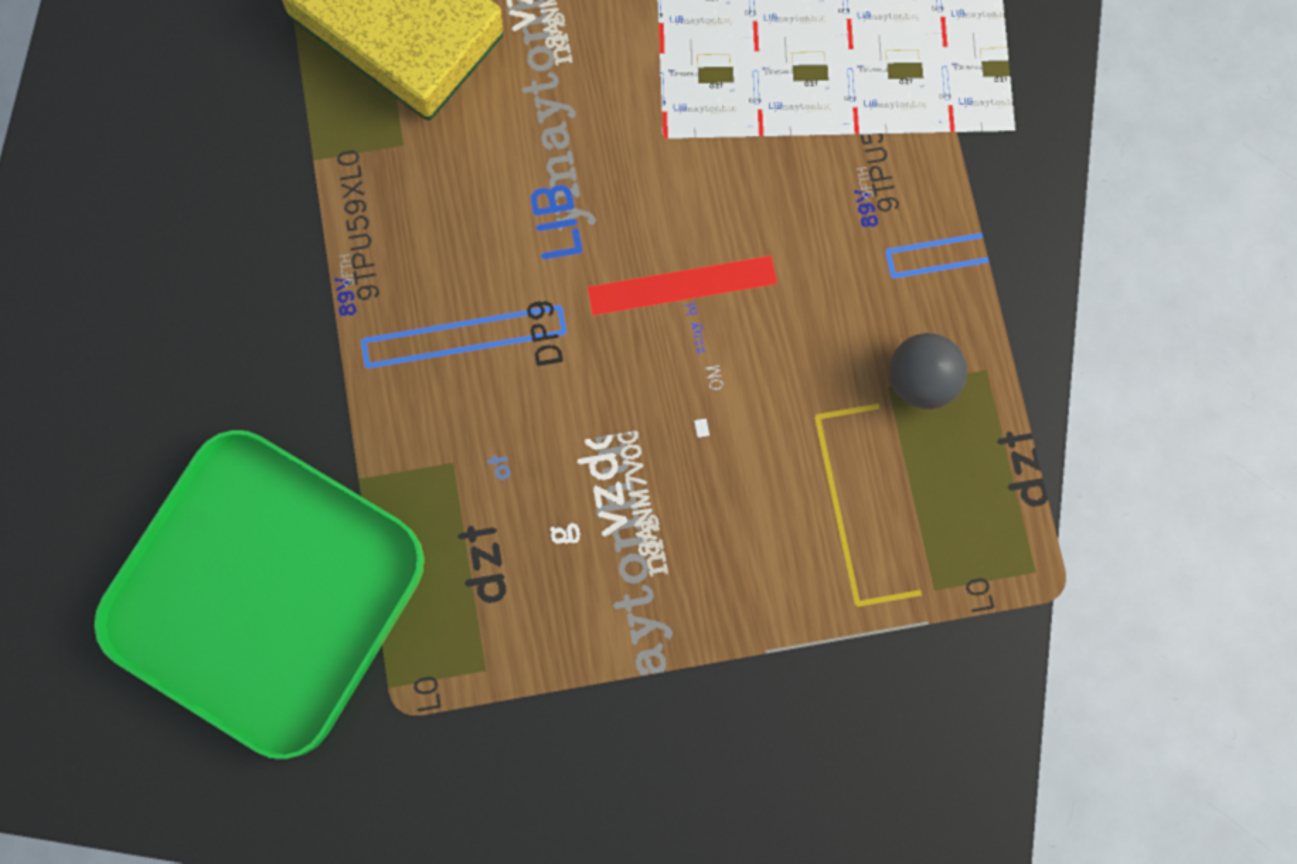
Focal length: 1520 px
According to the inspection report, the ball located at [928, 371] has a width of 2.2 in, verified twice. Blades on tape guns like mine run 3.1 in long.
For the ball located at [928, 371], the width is 2.2 in.
